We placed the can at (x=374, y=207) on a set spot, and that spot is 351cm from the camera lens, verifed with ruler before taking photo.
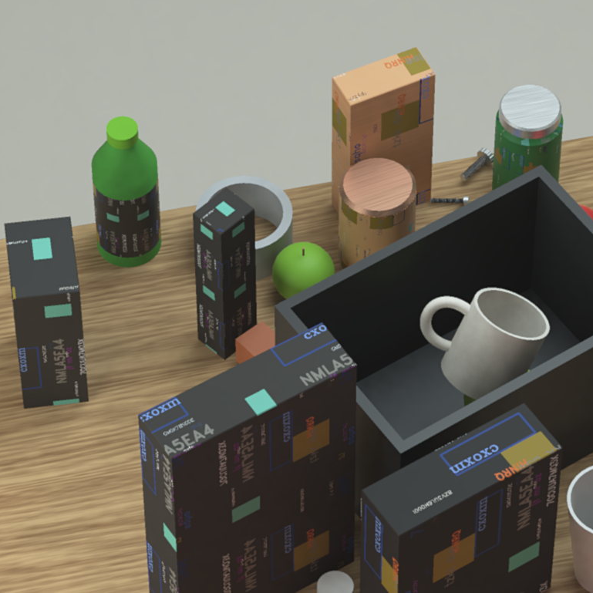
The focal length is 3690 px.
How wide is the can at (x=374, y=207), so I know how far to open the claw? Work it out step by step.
Distance = 351.0 cm, as given
Endpoints: (338, 213), (415, 213)
Span in pixels = 415 - 338 = 77 px
True span = distance * span in pixels / focal length = 351.0 * 77 / 3690 = 7.3 cm
